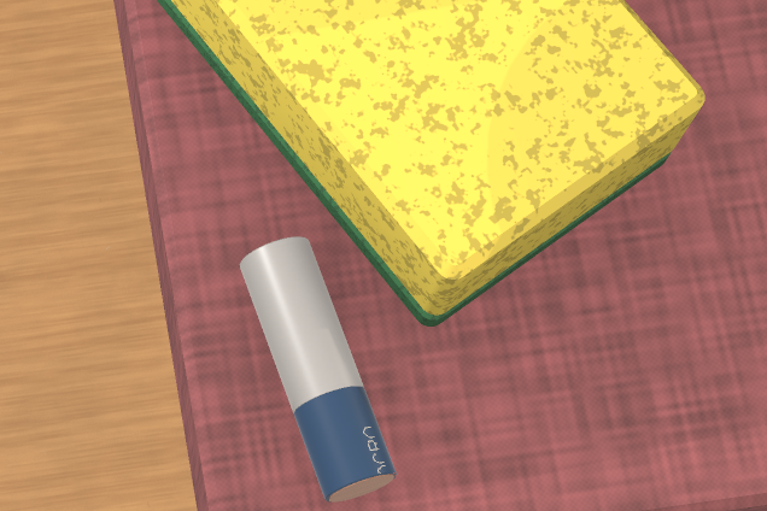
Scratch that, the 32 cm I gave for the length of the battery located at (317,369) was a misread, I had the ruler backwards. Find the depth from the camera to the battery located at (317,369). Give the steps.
Real size ≈ 5.1 cm
Edge pixels: (271, 242), (363, 494)
Size in pixels = √((363 − 271)² + (494 − 242)²) = 268 px
Focal length ≈ 2090 px
Depth = focal length × real size / size in pixels = 2090 × 5.1 / 268 = 39.8 cm
